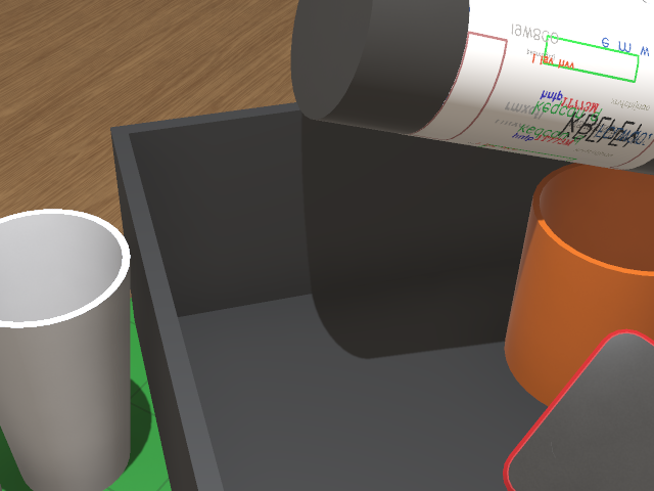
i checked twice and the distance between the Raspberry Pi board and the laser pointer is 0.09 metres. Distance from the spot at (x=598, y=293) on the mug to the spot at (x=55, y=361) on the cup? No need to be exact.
Between the spot at (x=55, y=361) on the cup and the spot at (x=598, y=293) on the mug, the distance is 0.23 metres.

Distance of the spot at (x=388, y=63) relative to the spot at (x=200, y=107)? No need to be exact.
The vector from the spot at (x=200, y=107) to the spot at (x=388, y=63) has a length of 2.11 metres.

